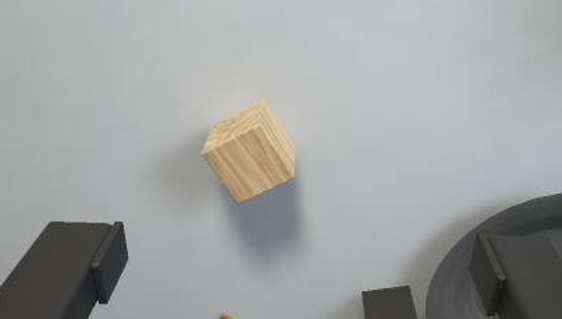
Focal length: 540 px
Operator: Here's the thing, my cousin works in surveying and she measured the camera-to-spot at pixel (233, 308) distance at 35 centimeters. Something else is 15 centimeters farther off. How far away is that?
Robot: 50 centimeters
